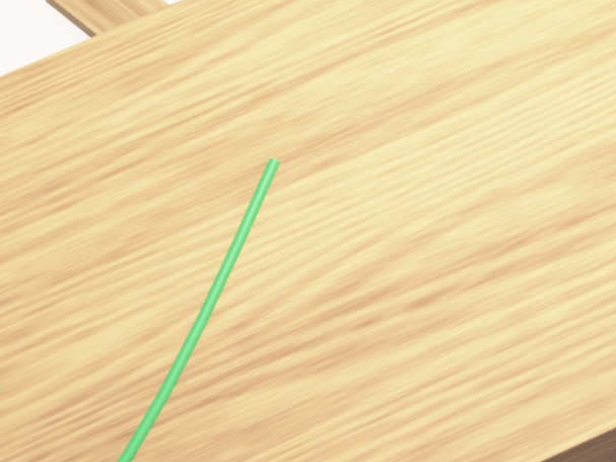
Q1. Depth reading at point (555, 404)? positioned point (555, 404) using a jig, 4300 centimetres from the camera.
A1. 4300 centimetres can't be right. It looks like about 67.7 centimetres.

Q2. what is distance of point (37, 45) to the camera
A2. 82.5 centimetres

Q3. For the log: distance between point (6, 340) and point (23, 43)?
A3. 17.3 centimetres

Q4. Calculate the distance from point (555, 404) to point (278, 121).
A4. 13.4 centimetres

